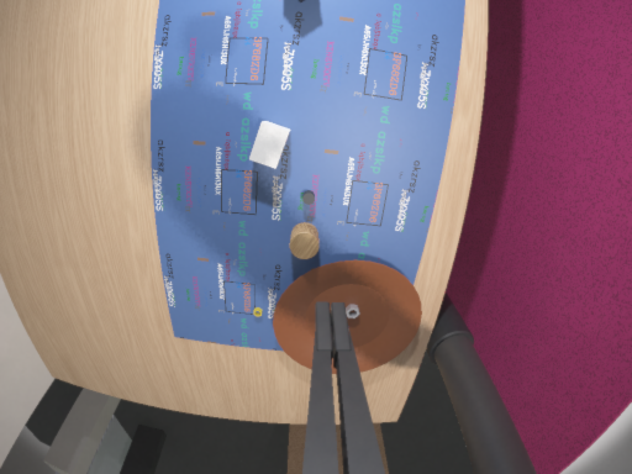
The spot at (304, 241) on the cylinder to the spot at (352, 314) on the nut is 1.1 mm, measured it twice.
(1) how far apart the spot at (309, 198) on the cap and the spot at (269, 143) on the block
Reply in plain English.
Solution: Looks like 85 mm.
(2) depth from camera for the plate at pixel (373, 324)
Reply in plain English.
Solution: Its depth is about 485 mm.
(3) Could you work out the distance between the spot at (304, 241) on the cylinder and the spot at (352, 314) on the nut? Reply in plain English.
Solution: That 1.1 mm doesn't fit this picture. I'd estimate 157 mm.
